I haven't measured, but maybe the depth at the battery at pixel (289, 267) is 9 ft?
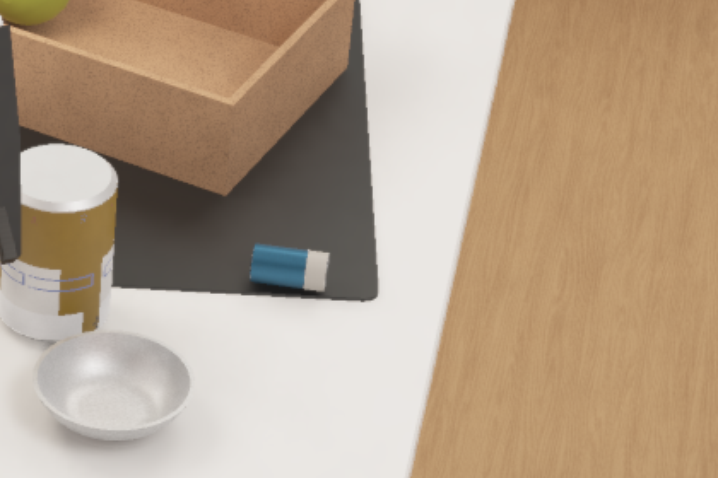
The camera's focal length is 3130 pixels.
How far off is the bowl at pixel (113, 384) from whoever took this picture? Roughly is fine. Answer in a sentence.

Seen from the camera, the bowl at pixel (113, 384) lies at a depth of 7 ft.

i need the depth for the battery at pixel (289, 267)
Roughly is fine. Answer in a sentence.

Seen from the camera, the battery at pixel (289, 267) lies at a depth of 7 ft.

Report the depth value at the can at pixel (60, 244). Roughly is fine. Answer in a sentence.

The distance between the lens and the can at pixel (60, 244) is 6 ft.

